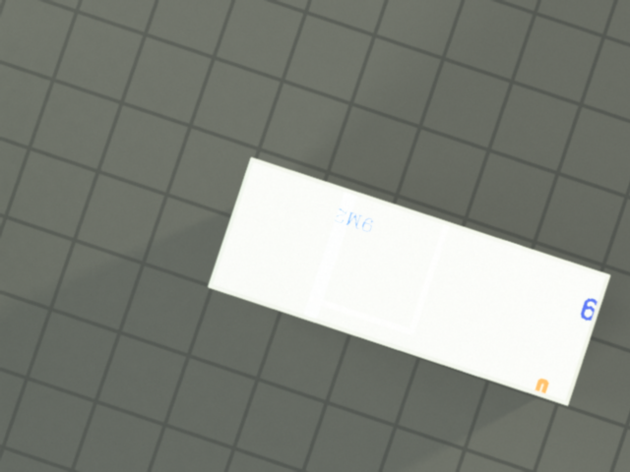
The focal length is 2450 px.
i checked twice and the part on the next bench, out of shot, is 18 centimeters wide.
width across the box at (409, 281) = 2.5 centimeters
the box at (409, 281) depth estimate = 45.9 centimeters
